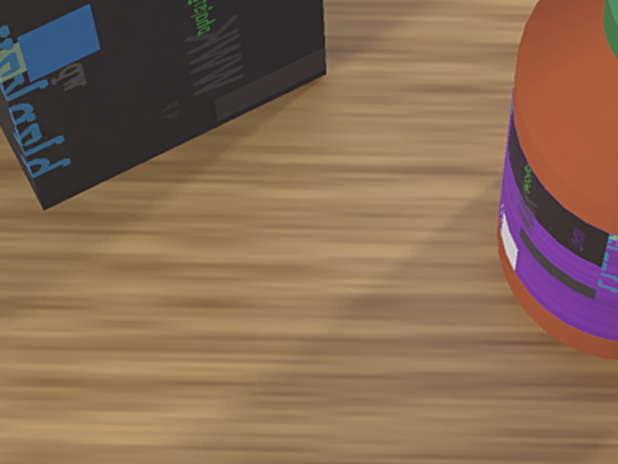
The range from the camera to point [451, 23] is 678 millimetres.
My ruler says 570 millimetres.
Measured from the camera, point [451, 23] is 570 millimetres away.
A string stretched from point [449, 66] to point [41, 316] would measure 93 millimetres.
